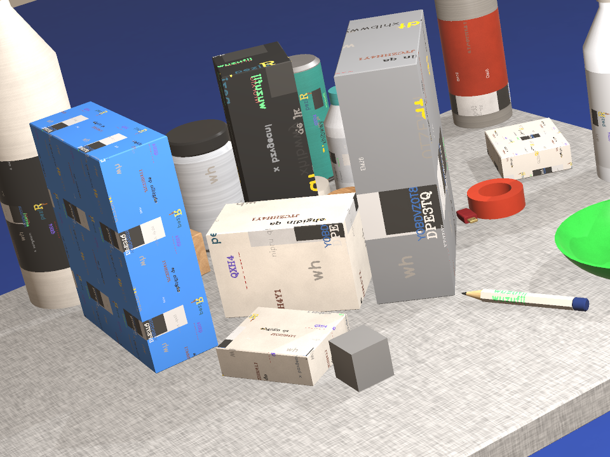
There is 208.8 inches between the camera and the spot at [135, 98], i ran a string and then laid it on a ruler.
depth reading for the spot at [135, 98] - 208.8 inches
